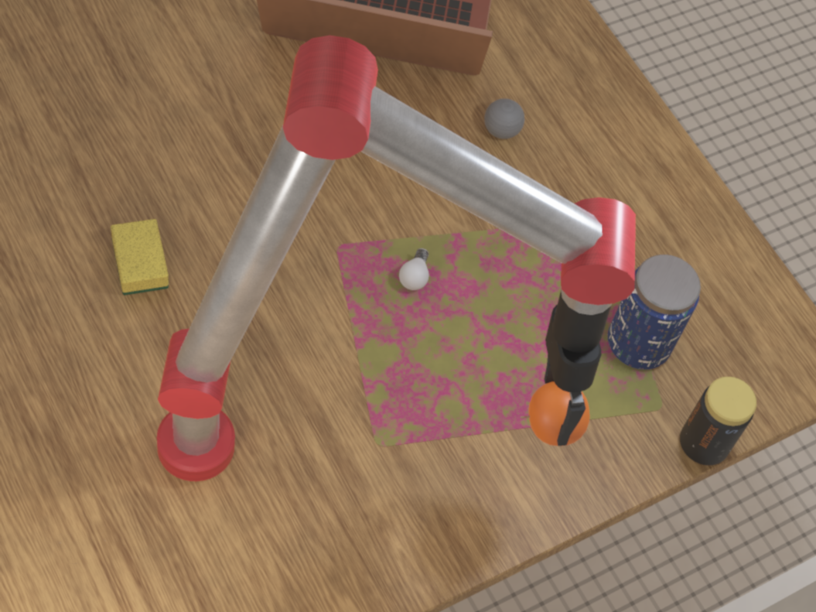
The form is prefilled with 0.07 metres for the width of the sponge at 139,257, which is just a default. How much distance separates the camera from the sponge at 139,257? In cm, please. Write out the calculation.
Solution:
True span ≈ 5.8 cm
Edge pixels: (116, 261), (162, 252)
Span in the image = √((162 - 116)² + (261 - 252)²) = 47 px
Focal length ≈ 1520 px
Depth = focal length · true span / span in the image = 1520 · 5.8 / 47 = 187.6 cm
